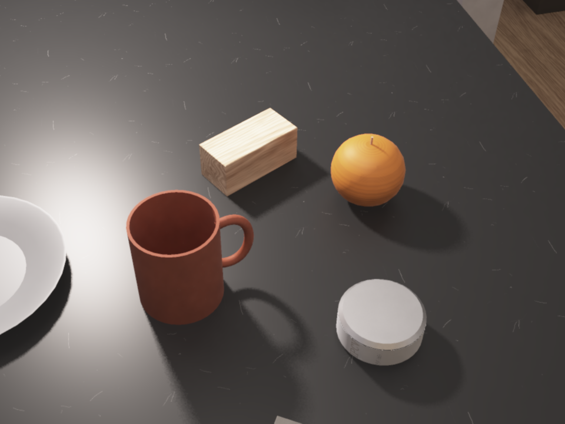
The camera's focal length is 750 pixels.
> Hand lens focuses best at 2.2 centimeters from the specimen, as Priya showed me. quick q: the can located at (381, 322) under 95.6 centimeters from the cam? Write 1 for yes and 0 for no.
1
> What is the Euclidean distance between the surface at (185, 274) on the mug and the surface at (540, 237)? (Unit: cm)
Roughly 40.7 centimeters.
